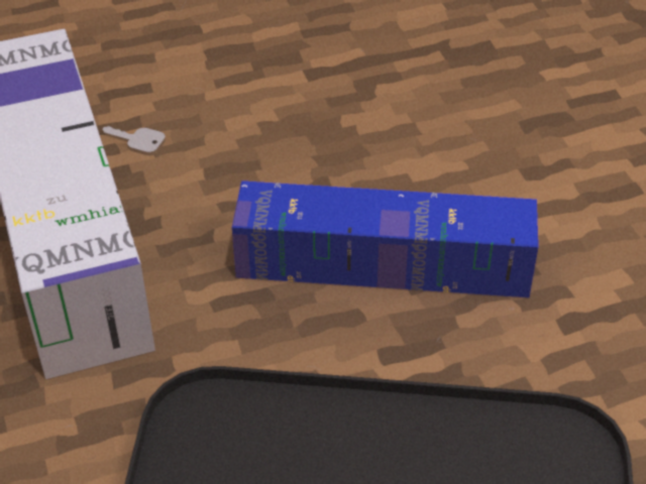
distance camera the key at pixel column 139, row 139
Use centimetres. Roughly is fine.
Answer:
82 cm.
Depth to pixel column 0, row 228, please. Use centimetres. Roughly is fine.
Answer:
77 cm.
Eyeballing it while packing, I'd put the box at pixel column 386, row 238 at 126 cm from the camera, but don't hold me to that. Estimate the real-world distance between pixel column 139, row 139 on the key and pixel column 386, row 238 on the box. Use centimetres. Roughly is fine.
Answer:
21 cm.
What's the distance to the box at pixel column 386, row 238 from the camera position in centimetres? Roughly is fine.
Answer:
70 cm.
